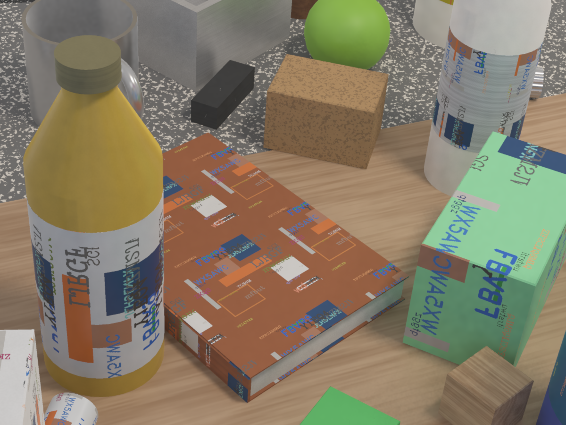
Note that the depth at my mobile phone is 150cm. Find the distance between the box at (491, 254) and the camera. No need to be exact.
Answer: Roughly 59cm
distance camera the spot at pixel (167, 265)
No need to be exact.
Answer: Roughly 65cm
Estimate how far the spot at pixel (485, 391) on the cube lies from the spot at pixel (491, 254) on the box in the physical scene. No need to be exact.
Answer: Roughly 7cm
